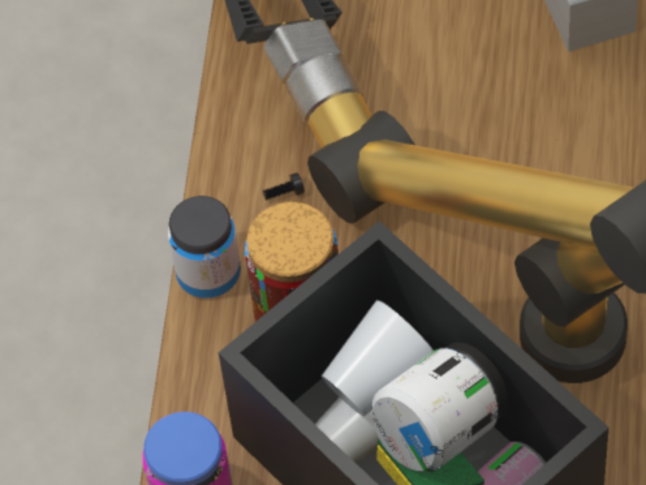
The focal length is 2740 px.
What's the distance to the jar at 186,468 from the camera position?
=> 8.3 feet
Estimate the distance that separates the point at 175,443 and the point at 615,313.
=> 1.5 feet
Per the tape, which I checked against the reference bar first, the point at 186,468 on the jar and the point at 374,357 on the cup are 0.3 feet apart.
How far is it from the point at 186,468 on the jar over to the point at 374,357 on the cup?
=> 0.3 feet
